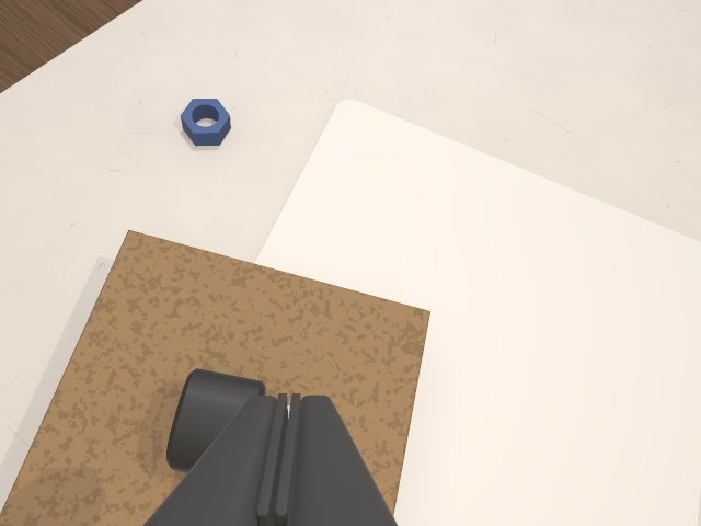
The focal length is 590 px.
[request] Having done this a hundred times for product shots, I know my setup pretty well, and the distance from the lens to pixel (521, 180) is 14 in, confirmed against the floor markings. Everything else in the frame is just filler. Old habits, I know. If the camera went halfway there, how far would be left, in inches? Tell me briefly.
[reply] That comes to 7 in.
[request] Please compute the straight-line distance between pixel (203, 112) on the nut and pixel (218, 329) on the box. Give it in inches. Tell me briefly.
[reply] Straight line: 6 in.
